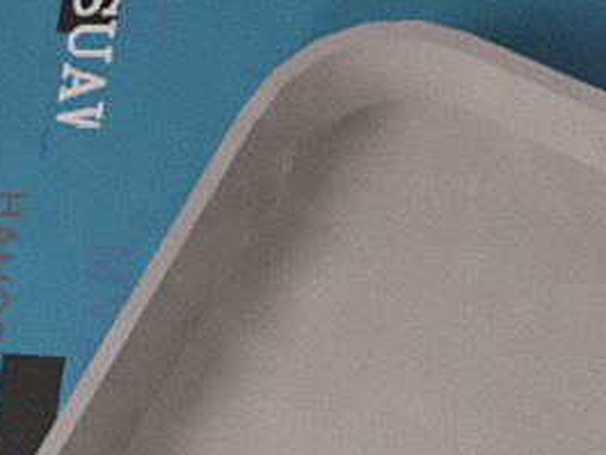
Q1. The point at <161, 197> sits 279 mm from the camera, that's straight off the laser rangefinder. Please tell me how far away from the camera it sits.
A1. 279 mm

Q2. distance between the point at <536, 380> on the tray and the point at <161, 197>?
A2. 138 mm

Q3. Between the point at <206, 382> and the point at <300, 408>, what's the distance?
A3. 32 mm

